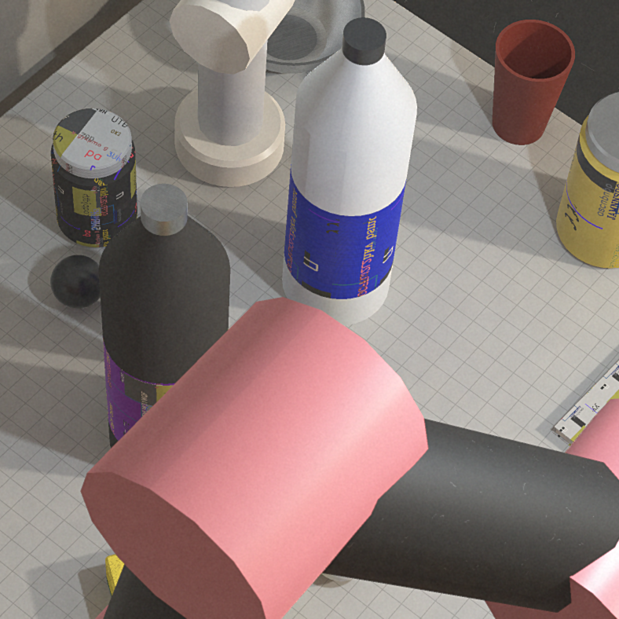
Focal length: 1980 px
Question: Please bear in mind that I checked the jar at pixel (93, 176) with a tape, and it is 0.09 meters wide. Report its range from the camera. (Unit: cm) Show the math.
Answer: Real size ≈ 9.0 cm (from the question)
Endpoints: (53, 179), (135, 176)
Size in the image = sqrt((135 - 53)^2 + (179 - 176)^2) = 82 px
Distance = focal length * real size / size in the image = 1980 * 9.0 / 82 = 217.3 cm
